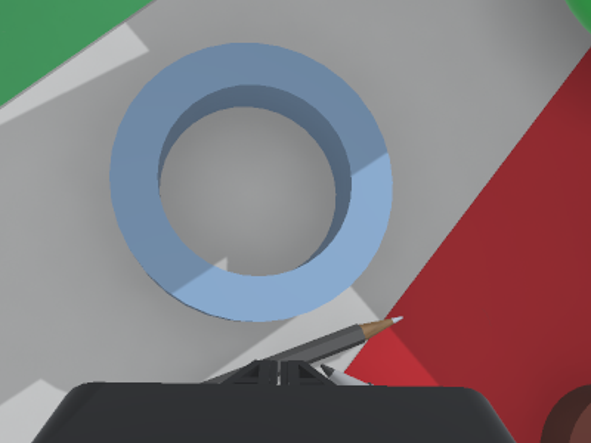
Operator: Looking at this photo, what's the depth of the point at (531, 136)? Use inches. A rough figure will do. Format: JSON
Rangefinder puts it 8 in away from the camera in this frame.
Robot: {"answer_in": 8}
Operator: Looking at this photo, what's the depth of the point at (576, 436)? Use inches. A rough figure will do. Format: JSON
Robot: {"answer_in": 7}
